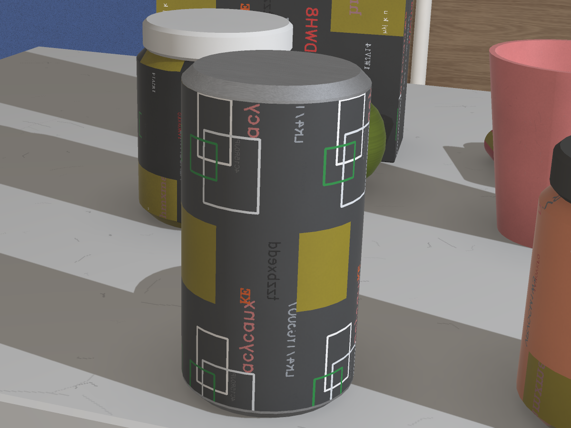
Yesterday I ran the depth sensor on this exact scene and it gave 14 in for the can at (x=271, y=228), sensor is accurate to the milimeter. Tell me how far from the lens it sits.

That's 14 in.

